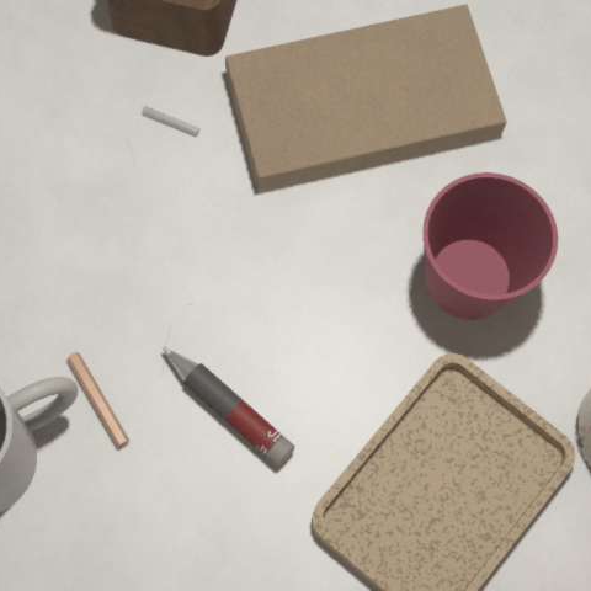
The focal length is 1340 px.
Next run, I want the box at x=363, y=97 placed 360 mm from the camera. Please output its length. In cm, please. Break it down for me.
Distance ≈ 86.0 cm
Edge pixels: (240, 124), (488, 68)
Size in pixels = sqrt((488 - 240)^2 + (124 - 68)^2) = 254 px
Actual size = distance * size in pixels / focal length = 86.0 * 254 / 1340 = 16.3 cm
